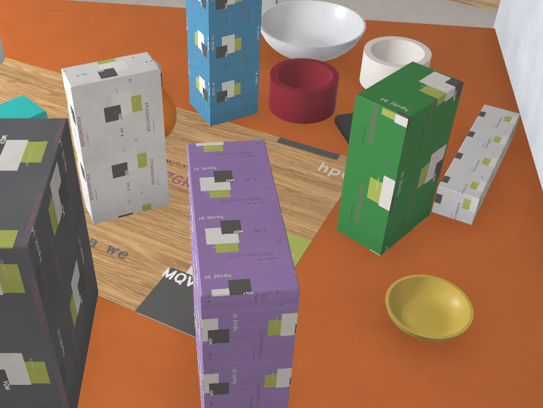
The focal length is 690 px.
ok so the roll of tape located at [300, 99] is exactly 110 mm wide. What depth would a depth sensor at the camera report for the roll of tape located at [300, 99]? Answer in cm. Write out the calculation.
Real span = 11.0 cm, as given
Edge pixels: (269, 89), (337, 92)
Span in the image = √((337 − 269)² + (92 − 89)²) = 68 px
Depth = focal length × real span ÷ span in the image = 690 × 11.0 ÷ 68 = 111.6 cm
